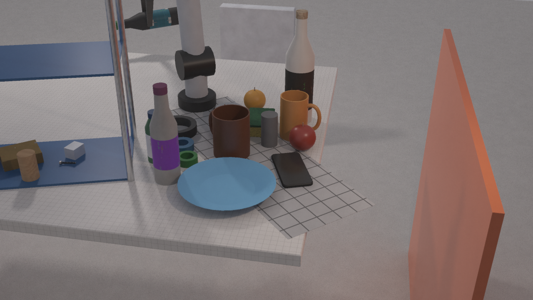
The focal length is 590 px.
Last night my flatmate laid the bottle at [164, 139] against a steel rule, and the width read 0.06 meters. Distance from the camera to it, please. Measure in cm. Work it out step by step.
Actual size = 6.0 cm (as stated)
Opposite edges: (150, 135), (177, 132)
Size in pixels = √((177 - 150)² + (135 - 132)²) = 27 px
Distance from the camera = focal length × actual size / size in pixels = 590 × 6.0 / 27 = 131.1 cm
